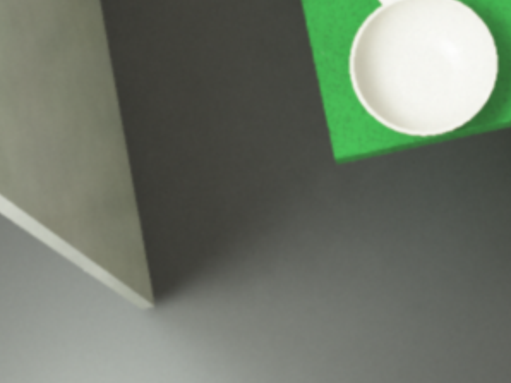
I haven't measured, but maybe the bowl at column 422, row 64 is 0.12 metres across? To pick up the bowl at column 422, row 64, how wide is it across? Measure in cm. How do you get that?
Distance from the camera ≈ 183.8 cm
Opposite edges: (373, 114), (474, 13)
Apparent size = sqrt((474 - 373)^2 + (114 - 13)^2) = 143 px
Focal length ≈ 1610 px
Physical size = distance from the camera * apparent size / focal length = 183.8 * 143 / 1610 = 16.3 cm
